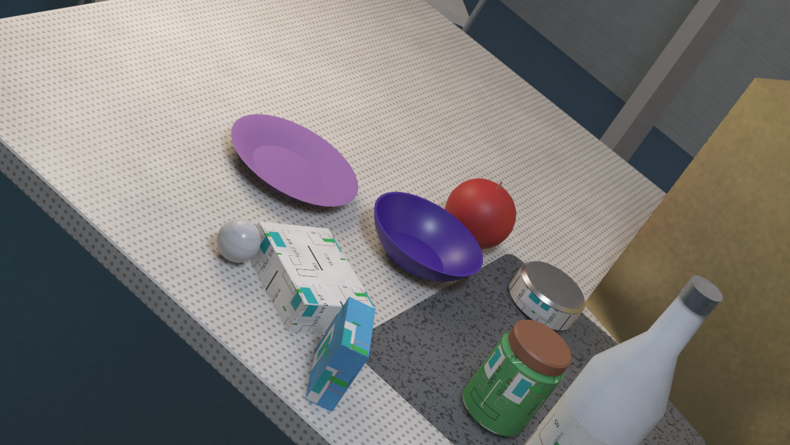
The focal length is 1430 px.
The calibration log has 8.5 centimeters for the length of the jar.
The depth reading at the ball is 100.6 centimeters.
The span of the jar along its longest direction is 8.5 centimeters.
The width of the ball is 3.1 centimeters.
